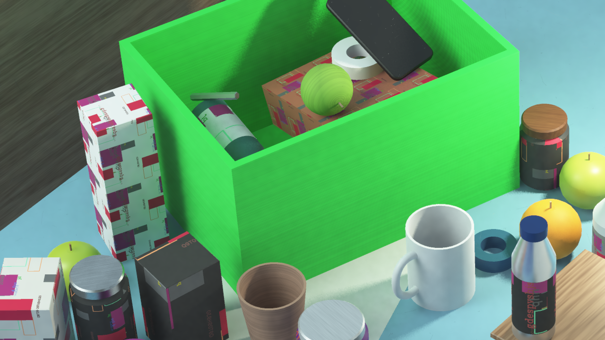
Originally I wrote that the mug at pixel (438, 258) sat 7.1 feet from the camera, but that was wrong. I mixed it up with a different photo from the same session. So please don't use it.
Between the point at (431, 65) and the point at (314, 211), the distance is 1.1 feet.
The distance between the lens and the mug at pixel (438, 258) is 8.6 feet.
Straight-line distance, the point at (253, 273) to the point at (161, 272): 0.4 feet.
